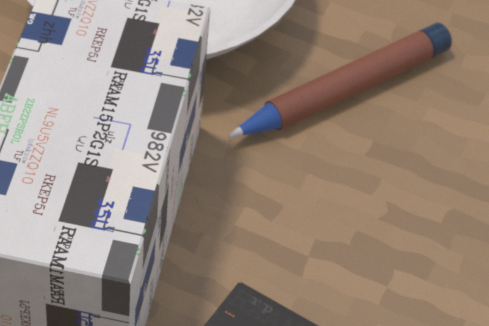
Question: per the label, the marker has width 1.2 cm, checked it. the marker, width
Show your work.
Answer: True size ~ 1.2 cm (your figure)
Answer: 1.2 cm
